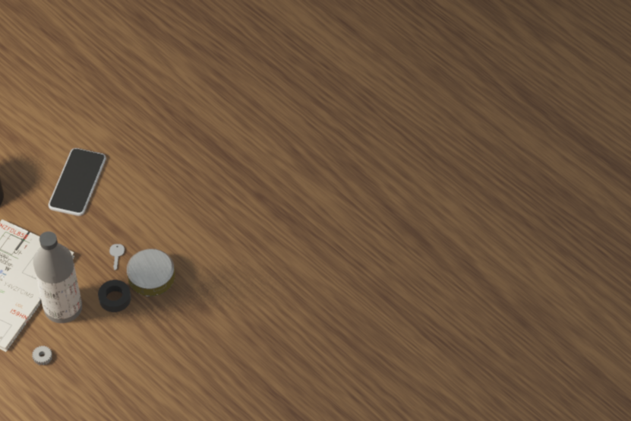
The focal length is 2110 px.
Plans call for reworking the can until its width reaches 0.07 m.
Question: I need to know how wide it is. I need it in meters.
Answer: approximately 0.08 m

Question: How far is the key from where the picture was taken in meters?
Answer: approximately 3.83 m

